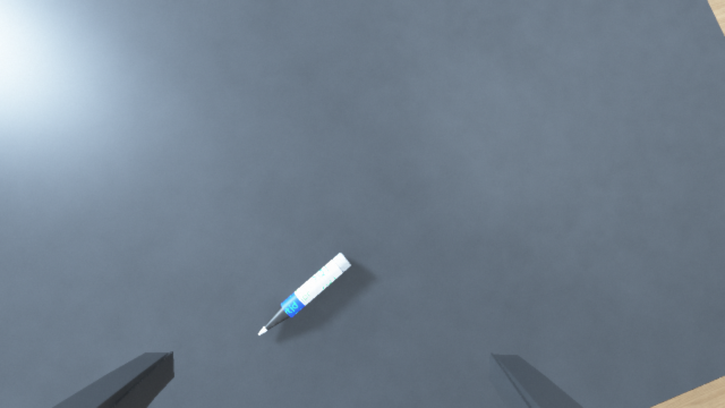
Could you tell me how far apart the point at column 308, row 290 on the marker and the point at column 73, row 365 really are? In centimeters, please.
24.4
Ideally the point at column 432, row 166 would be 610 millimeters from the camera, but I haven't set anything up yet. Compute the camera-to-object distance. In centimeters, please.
41.3
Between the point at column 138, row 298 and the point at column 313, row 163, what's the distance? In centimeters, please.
22.9
